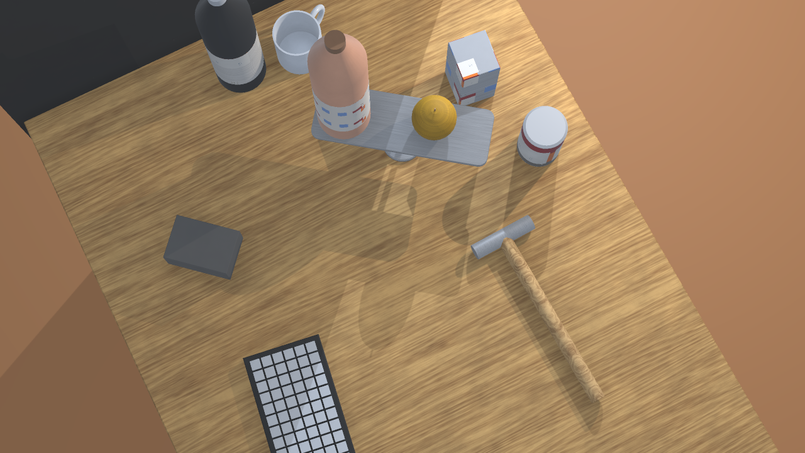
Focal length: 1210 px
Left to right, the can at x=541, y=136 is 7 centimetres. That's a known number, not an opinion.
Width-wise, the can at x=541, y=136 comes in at 7 centimetres.
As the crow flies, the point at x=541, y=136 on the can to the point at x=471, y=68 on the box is 16 centimetres.
